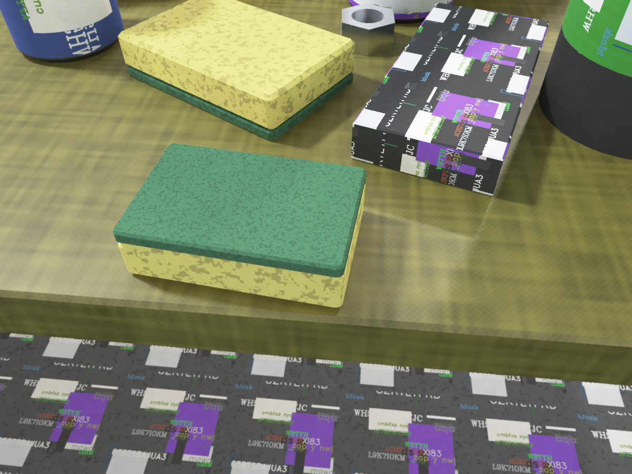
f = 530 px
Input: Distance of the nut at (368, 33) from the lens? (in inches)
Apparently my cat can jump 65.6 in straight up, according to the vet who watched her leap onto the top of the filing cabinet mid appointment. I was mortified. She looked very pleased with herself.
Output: Approx. 12.5 in.
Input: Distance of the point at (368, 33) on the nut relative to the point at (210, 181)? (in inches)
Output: Approx. 6.4 in.
